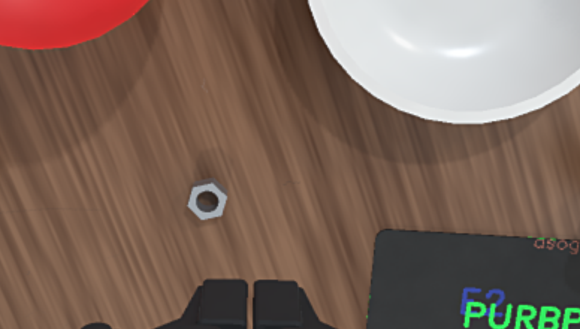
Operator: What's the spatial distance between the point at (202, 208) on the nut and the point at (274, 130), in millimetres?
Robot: 29 mm
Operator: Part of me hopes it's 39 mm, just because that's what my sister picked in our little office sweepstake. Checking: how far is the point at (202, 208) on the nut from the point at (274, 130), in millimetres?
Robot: 29 mm
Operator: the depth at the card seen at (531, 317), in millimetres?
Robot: 228 mm
